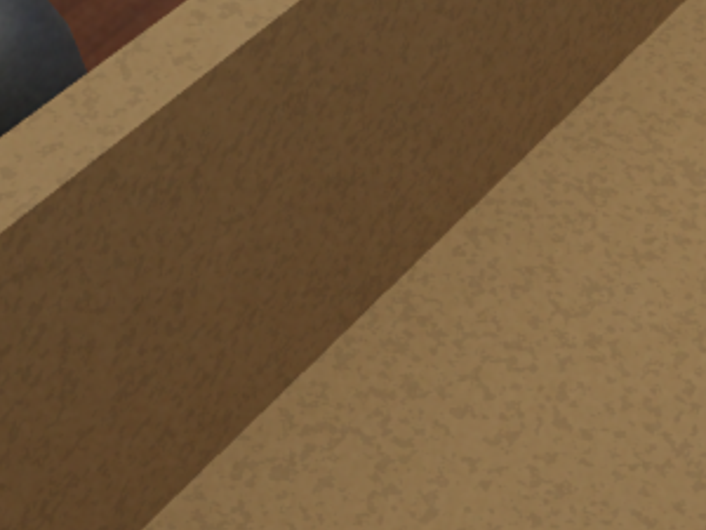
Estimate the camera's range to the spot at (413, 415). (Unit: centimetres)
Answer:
approximately 25.5 cm
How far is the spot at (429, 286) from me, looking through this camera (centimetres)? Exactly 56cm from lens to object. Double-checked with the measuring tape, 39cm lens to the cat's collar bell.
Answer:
56 cm
